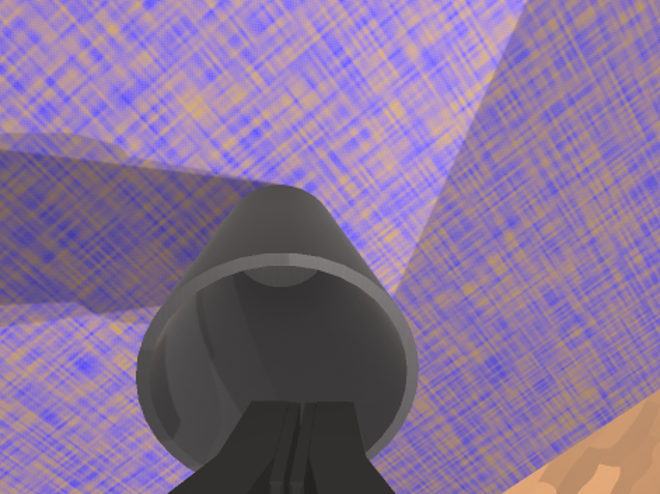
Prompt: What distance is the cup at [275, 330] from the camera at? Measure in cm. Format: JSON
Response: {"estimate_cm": 20.8}

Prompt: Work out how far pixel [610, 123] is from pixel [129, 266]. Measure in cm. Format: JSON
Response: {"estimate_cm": 21.4}

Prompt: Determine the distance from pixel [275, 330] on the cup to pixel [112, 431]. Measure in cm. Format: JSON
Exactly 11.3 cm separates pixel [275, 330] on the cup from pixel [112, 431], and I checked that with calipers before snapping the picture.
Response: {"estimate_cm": 11.3}

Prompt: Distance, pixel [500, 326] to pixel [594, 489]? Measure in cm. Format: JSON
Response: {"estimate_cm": 13.1}

